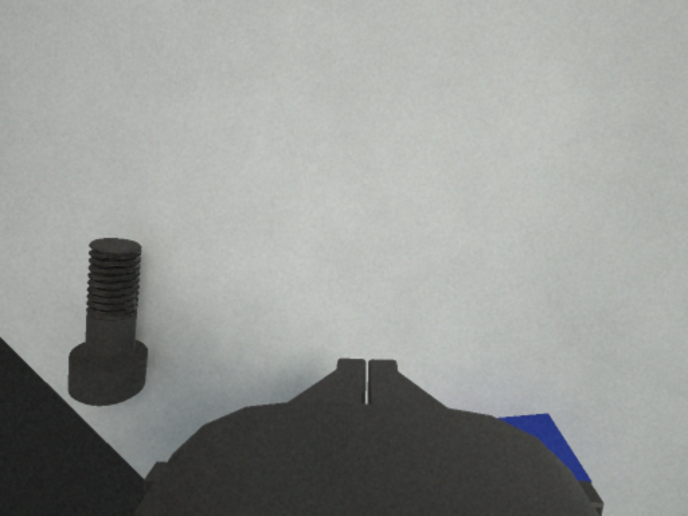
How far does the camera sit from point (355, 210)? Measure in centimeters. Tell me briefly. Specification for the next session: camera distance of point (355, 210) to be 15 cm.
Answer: Its depth is about 17 centimeters.
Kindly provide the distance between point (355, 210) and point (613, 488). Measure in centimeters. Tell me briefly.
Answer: roughly 17.9 centimeters
